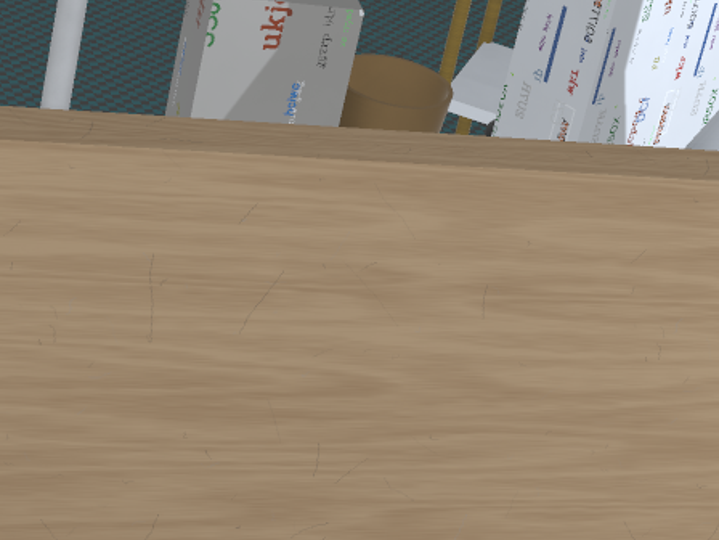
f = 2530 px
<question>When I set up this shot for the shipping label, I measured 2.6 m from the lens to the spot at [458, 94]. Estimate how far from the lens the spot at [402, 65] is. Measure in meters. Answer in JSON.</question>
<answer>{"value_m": 1.54}</answer>
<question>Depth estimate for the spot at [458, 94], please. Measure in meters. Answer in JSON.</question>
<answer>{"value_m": 2.6}</answer>
